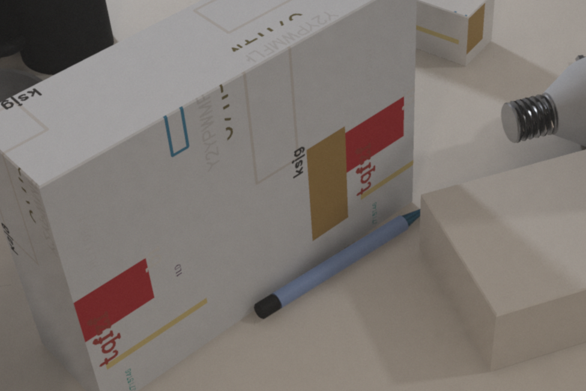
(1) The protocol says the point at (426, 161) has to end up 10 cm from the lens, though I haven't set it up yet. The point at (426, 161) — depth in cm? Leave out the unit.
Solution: 67
